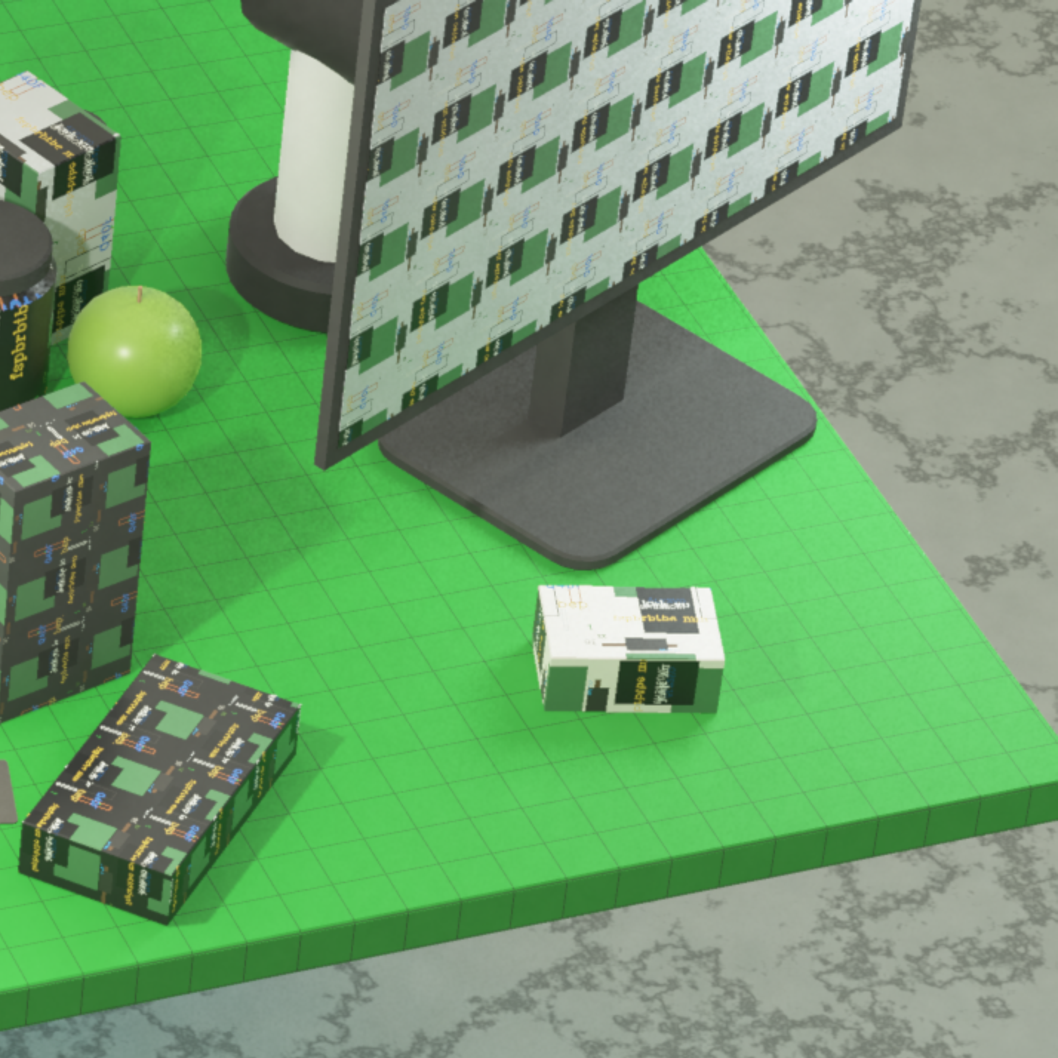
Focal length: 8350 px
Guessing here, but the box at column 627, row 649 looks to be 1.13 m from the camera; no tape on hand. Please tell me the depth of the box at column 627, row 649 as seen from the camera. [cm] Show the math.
True size ≈ 10.2 cm
Edges: (533, 648), (722, 650)
Size in the image = √((722 − 533)² + (650 − 648)²) = 189 px
Depth = focal length × true size ÷ size in the image = 8350 × 10.2 ÷ 189 = 450.6 cm
